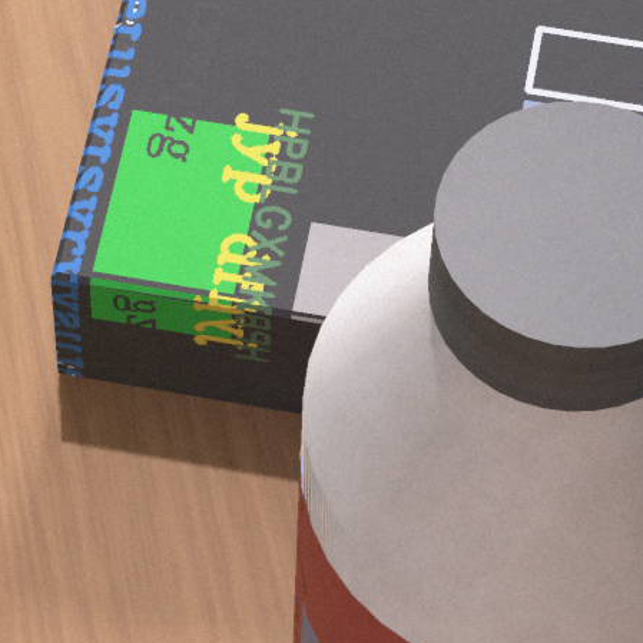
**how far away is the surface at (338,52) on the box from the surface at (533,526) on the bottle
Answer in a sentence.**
The distance from the surface at (533,526) on the bottle to the surface at (338,52) on the box is 136mm.

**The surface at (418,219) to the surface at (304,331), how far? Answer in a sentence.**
The segment joining the surface at (418,219) and the surface at (304,331) has a length of 22mm.

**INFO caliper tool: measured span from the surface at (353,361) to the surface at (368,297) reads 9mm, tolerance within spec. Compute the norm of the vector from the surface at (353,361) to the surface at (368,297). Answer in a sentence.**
The surface at (353,361) and the surface at (368,297) are 9mm apart.

